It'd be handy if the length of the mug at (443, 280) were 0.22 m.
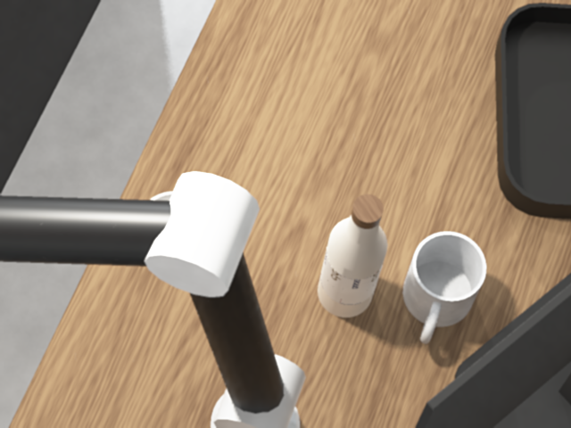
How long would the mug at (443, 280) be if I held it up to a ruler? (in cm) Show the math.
Distance from the camera ≈ 190.4 cm
Edge pixels: (421, 336), (461, 234)
Size in pixels = √((461 - 421)² + (336 - 234)²) = 110 px
Focal length ≈ 1800 px
Physical size = distance from the camera · size in pixels / focal length = 190.4 · 110 / 1800 = 11.6 cm
